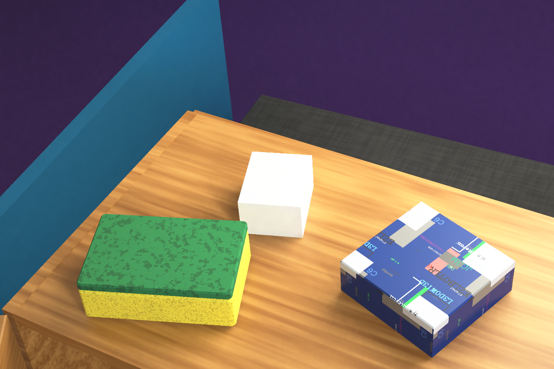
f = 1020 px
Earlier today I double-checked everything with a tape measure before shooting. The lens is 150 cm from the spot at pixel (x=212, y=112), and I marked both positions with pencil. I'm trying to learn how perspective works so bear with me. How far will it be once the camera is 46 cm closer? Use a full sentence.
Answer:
That would be 104 cm.
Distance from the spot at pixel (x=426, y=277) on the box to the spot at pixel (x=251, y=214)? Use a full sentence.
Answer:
Going straight from the spot at pixel (x=426, y=277) on the box to the spot at pixel (x=251, y=214) covers 13.1 cm.
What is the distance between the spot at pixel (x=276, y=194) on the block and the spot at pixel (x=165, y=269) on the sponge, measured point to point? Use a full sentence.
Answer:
The Euclidean distance from the spot at pixel (x=276, y=194) on the block to the spot at pixel (x=165, y=269) on the sponge measures 9.6 cm.
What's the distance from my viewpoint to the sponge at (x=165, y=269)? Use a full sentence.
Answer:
The scene depth at the sponge at (x=165, y=269) is 63.3 cm.
